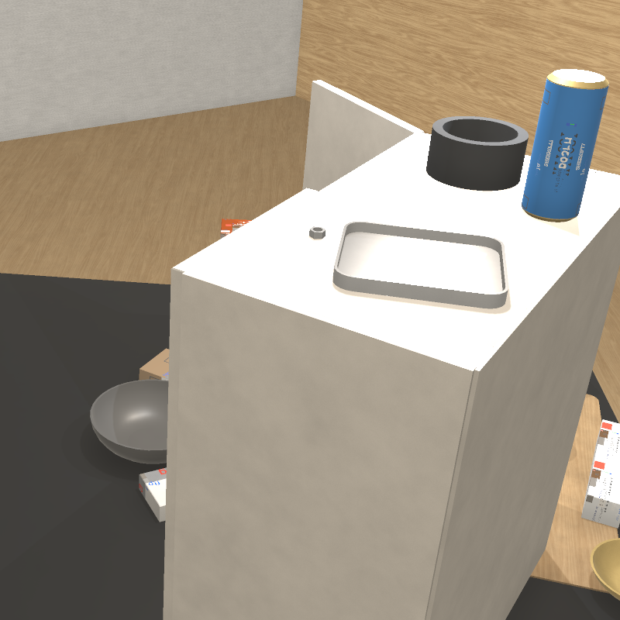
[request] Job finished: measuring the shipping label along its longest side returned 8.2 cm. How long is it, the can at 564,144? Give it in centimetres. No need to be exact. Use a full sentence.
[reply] Along its longest axis, the can at 564,144 measures 14 cm.
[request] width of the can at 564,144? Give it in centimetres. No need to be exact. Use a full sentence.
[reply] In reality, the can at 564,144 is 5 cm wide.
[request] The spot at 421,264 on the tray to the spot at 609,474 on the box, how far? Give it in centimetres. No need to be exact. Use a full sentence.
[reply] As the crow flies, the spot at 421,264 on the tray to the spot at 609,474 on the box is 69 cm.
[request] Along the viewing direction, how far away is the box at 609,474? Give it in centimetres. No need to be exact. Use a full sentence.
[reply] The distance from the camera to the box at 609,474 is 136 cm.
